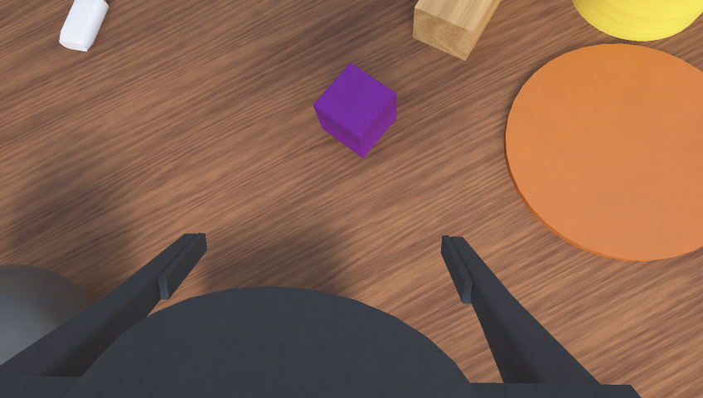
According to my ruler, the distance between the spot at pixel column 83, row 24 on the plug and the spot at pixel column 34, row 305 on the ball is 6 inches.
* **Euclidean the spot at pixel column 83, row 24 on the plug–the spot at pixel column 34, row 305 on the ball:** 6 inches
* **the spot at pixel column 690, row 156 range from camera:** 7 inches
